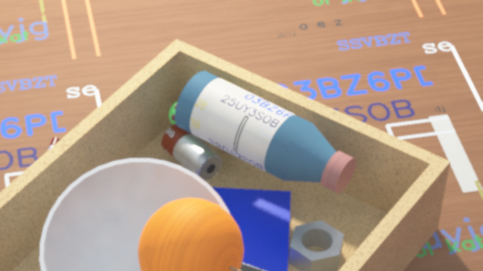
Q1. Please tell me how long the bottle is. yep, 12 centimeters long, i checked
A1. 12 centimeters, as you mentioned.

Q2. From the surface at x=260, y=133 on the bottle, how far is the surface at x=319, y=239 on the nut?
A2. Straight line: 8 centimeters.

